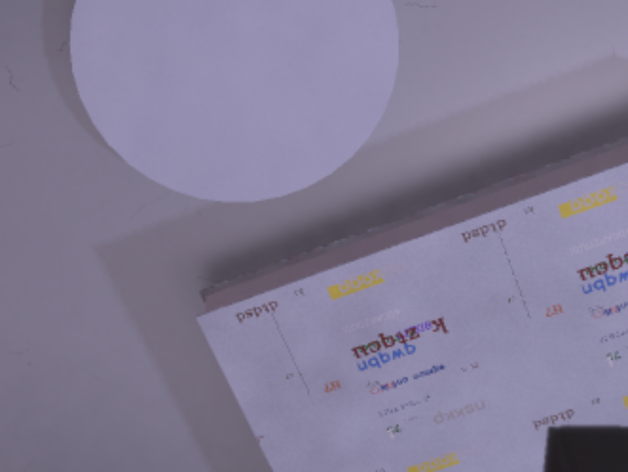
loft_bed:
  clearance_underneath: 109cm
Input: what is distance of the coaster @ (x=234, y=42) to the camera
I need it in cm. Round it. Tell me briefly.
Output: About 29cm.
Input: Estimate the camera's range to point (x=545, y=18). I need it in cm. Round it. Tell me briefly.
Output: 30cm.
